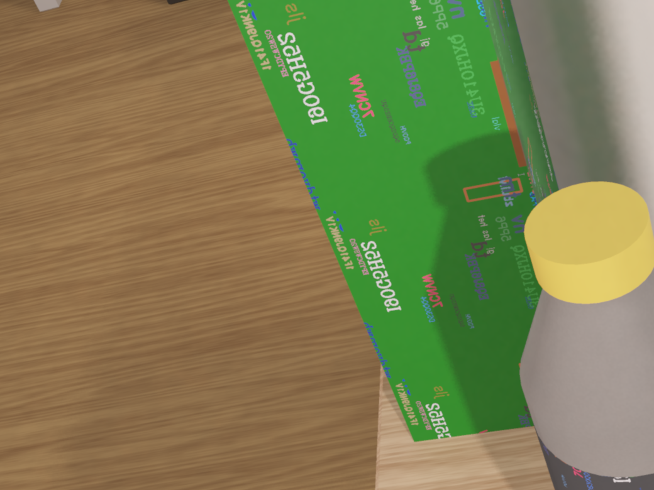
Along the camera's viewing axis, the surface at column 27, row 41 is 256.9 cm out.
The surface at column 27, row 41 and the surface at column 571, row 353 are 241.2 cm apart.
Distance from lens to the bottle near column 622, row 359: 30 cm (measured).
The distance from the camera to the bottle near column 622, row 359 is 30 cm.
